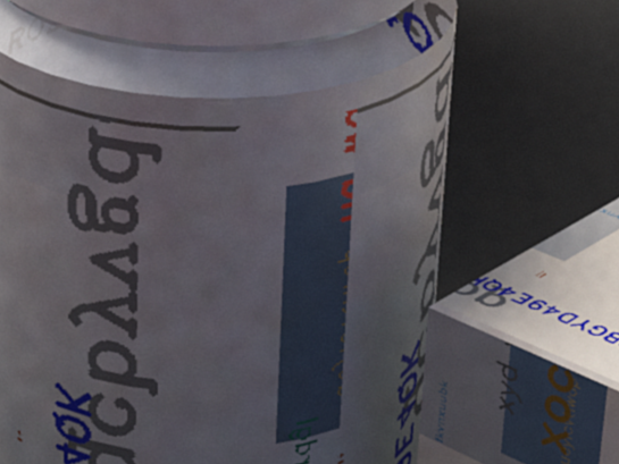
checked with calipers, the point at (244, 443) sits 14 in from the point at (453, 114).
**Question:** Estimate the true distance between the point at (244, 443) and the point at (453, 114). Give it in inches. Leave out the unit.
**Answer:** 14

